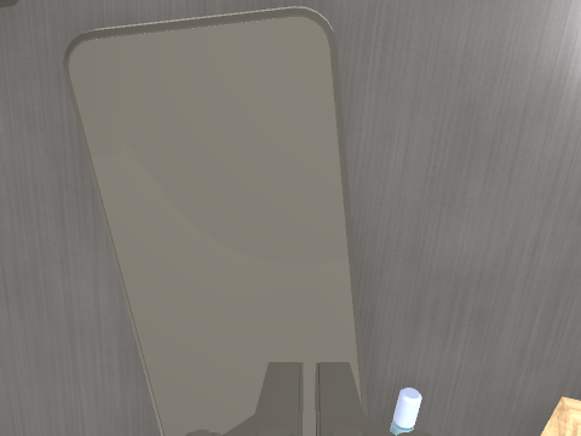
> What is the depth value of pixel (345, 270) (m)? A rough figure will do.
0.18
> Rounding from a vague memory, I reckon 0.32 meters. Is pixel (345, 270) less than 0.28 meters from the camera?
yes
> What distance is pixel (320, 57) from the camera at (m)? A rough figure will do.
0.16
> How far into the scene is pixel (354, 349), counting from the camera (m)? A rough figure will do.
0.19
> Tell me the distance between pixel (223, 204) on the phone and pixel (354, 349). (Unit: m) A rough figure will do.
0.06
